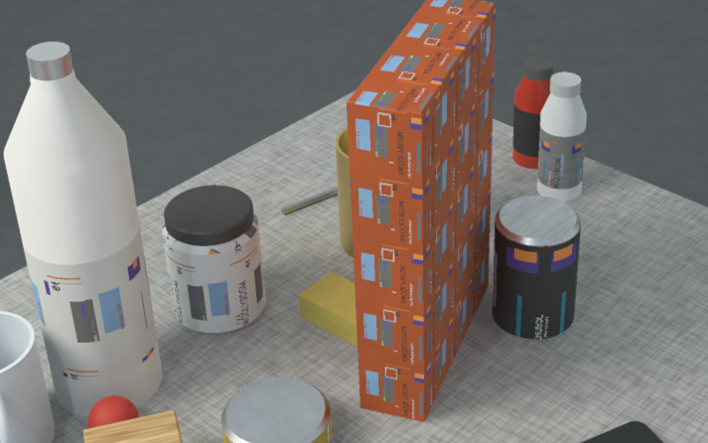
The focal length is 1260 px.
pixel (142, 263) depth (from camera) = 101.7 centimeters
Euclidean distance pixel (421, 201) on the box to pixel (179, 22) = 266.8 centimeters
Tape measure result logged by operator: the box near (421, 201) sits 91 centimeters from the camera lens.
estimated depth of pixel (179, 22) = 347.4 centimeters
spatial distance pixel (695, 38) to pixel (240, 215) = 247.7 centimeters
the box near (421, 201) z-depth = 91 centimeters
